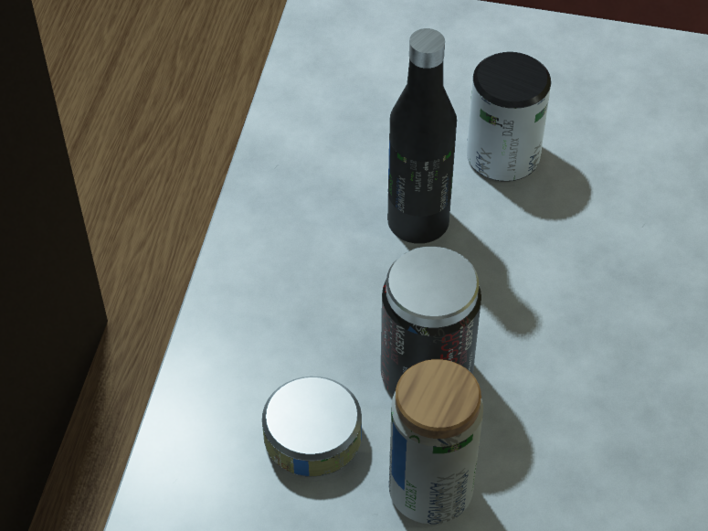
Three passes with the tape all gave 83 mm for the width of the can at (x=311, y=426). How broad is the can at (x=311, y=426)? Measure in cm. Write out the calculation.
Real size ≈ 8.3 cm (given)
Answer: 8.3 cm
